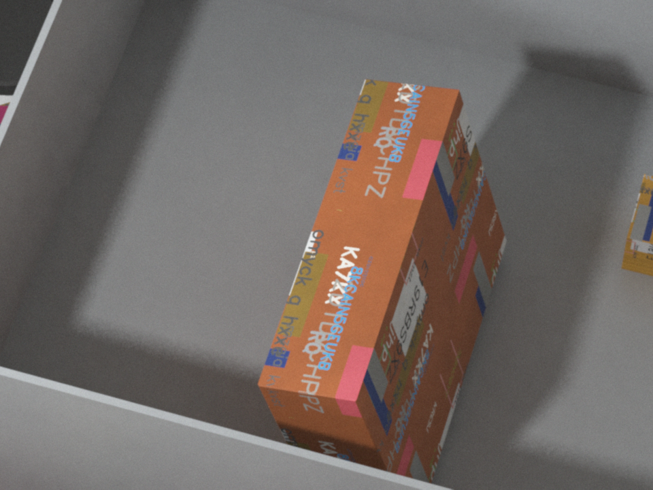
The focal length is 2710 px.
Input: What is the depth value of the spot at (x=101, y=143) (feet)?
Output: 5.9
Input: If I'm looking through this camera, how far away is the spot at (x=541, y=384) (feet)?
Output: 5.6
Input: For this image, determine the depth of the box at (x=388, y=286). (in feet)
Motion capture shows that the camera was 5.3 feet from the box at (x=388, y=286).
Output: 5.3
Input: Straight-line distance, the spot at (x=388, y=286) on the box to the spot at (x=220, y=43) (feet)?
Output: 1.2
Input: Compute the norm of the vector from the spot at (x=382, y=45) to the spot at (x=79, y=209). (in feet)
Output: 0.8
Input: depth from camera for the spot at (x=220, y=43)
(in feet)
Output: 6.3
